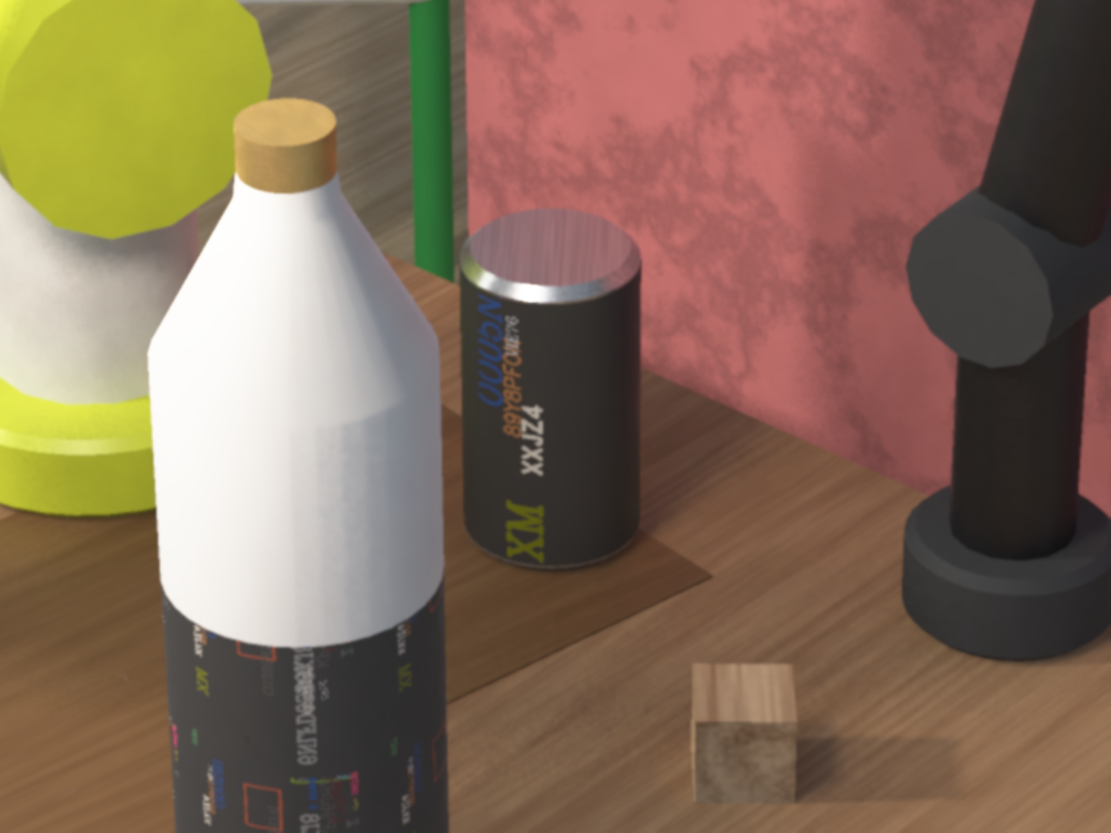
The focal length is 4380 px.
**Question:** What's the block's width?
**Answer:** 0.1 feet.

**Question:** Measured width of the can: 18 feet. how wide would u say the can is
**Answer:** About 0.2 feet, going by the photo. Is 18 feet a typo?

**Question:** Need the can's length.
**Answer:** 0.4 feet.

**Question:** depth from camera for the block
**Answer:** 4.9 feet.

